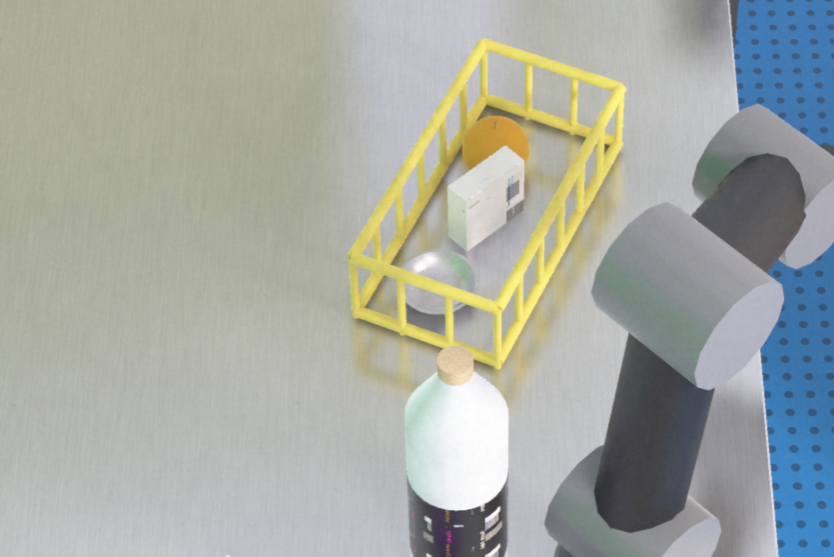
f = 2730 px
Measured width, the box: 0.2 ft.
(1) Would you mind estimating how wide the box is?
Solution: 0.2 ft
